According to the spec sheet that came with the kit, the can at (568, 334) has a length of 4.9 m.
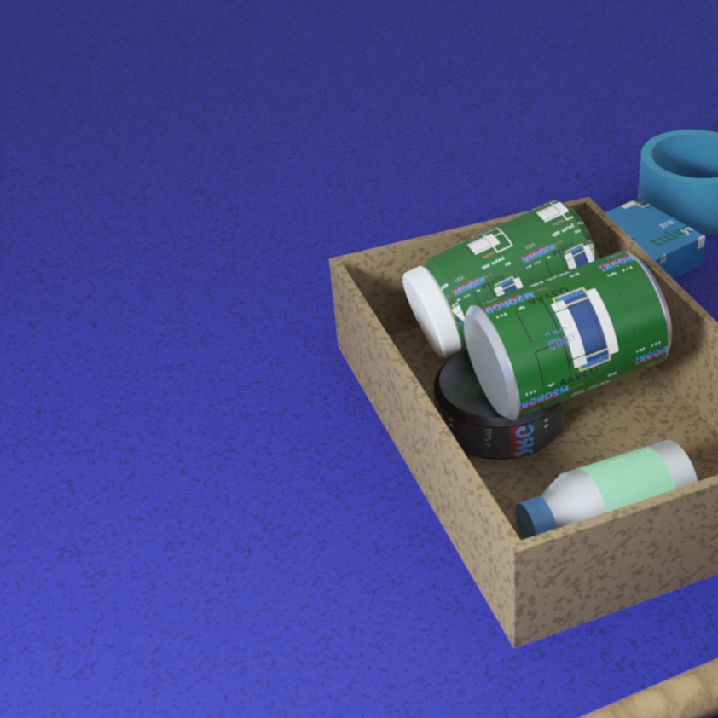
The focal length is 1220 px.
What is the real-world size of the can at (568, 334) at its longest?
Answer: I think there's been a mix-up: it looks like 4.9 in, not 4.9 m.
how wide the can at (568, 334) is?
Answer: approximately 2.8 in
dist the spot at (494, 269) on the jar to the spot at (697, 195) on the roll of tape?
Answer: approximately 9.9 in
